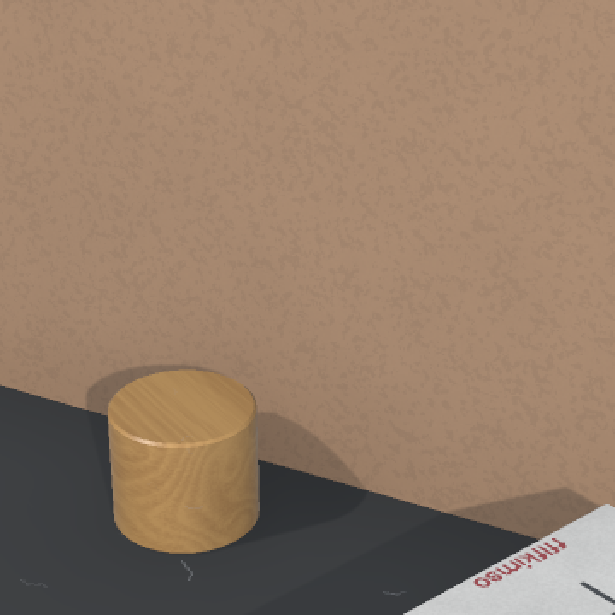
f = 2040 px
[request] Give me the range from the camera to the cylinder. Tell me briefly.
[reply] The distance from the camera to the cylinder is 19.8 inches.
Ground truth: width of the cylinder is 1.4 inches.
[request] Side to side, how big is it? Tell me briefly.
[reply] Measured across, the cylinder comes to 1.4 inches.
